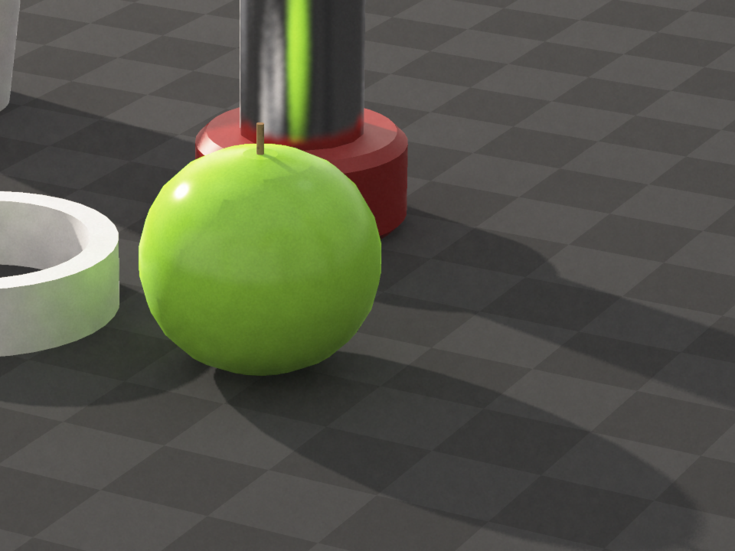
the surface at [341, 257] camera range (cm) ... 101.5
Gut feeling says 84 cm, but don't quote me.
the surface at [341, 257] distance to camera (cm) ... 101.5
